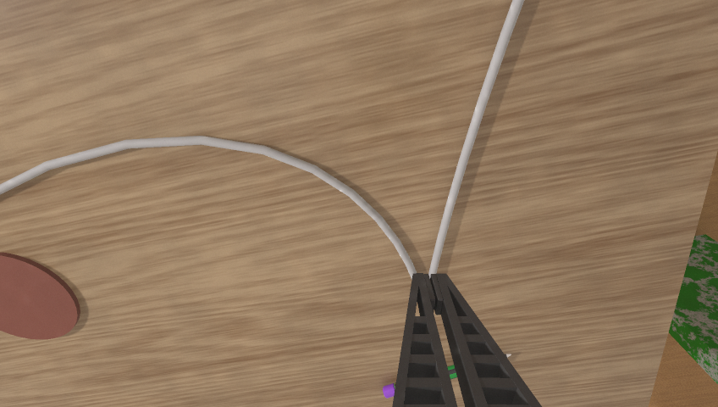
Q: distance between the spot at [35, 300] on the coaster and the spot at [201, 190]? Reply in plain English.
Straight-line distance, the spot at [35, 300] on the coaster to the spot at [201, 190]: 198 mm.

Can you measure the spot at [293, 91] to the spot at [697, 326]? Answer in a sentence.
The direct distance between the spot at [293, 91] and the spot at [697, 326] works out to 1311 mm.

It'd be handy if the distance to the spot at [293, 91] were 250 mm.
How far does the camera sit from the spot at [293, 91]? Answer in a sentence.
The spot at [293, 91] is at a depth of 229 mm.

